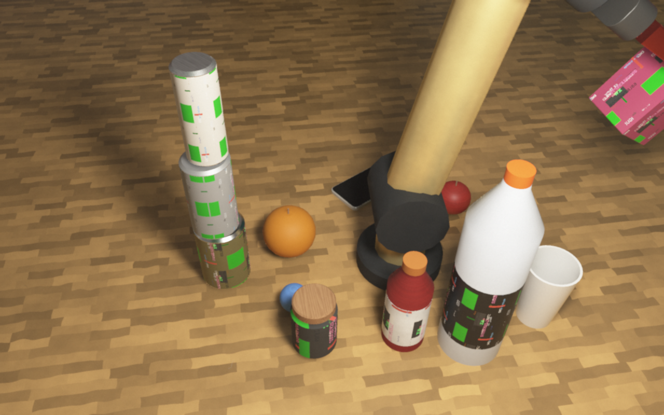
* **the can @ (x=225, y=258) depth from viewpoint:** 81.2 centimeters.
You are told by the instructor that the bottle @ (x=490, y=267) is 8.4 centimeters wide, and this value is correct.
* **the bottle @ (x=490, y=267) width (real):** 8.4 centimeters.
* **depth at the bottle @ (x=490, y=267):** 63.7 centimeters.
